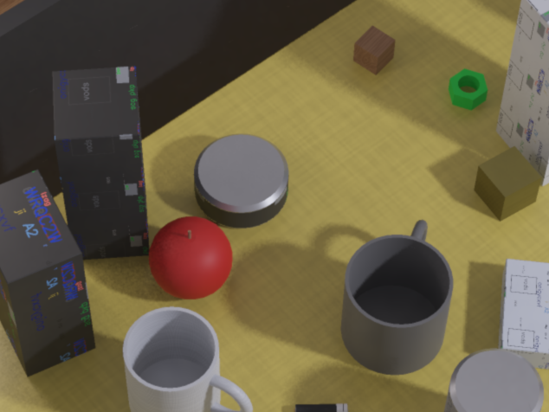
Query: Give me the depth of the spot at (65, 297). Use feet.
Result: 5
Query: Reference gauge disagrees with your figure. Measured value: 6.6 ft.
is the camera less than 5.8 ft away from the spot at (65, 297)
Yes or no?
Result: no
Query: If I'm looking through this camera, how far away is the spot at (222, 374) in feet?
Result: 6.9
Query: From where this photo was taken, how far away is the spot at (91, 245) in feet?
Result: 7.1
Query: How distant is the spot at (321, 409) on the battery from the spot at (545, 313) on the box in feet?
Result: 0.9
